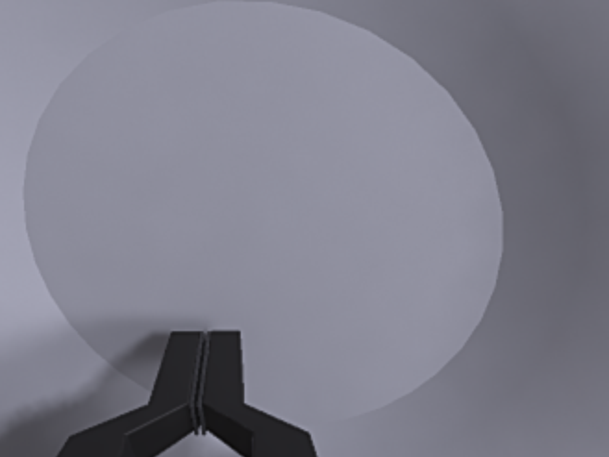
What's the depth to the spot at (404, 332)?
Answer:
14.2 cm
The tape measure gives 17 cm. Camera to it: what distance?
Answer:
17 cm
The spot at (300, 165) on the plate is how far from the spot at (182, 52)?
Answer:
4.3 cm
